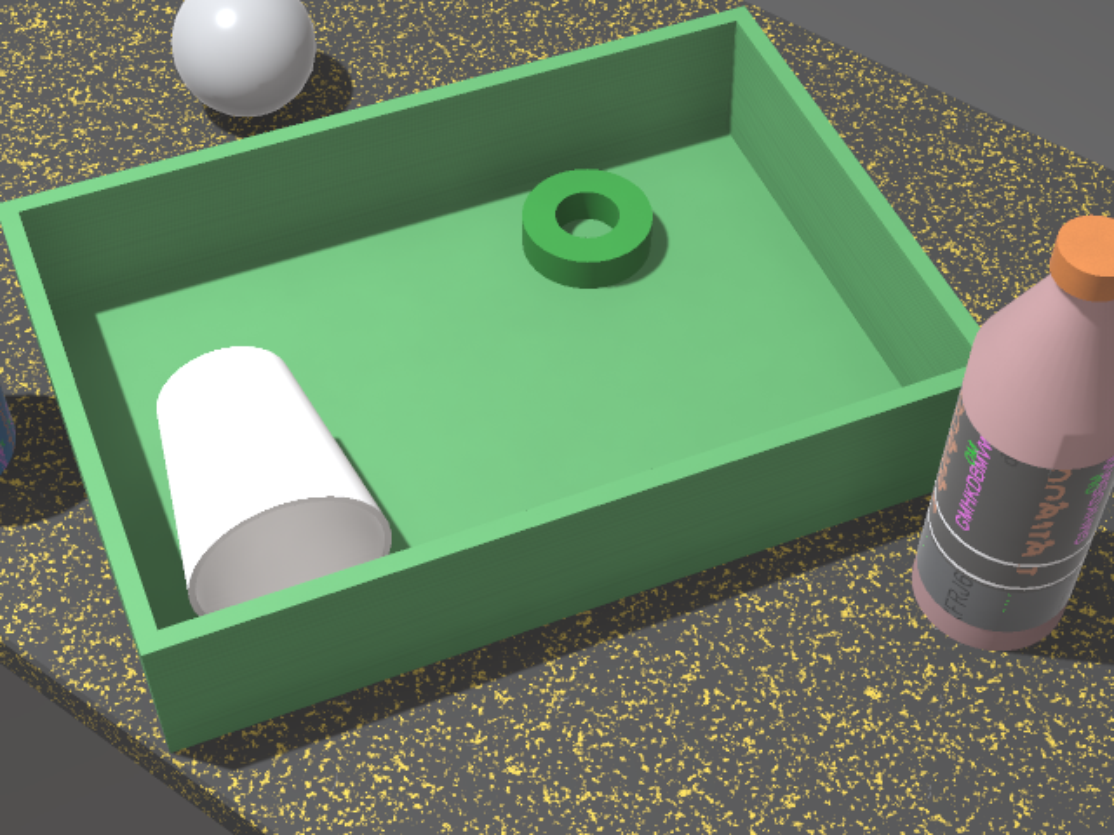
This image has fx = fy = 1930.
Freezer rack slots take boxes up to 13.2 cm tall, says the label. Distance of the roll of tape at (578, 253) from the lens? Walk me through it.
Real span ≈ 6.3 cm
Edges: (523, 228), (651, 228)
Span in pixels = 651 - 523 = 128 px
Distance = focal length * real span / span in pixels = 1930 * 6.3 / 128 = 95.0 cm
